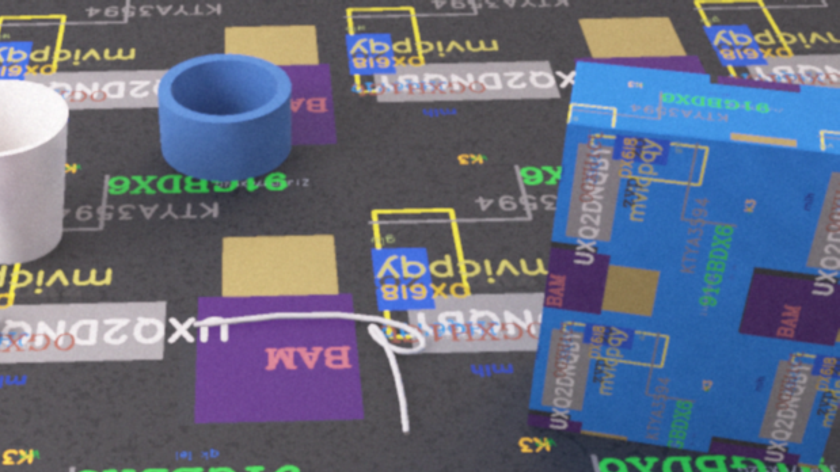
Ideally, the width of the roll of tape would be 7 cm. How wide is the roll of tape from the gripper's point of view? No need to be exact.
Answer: roughly 9 cm
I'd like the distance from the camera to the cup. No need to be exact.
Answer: 90 cm.
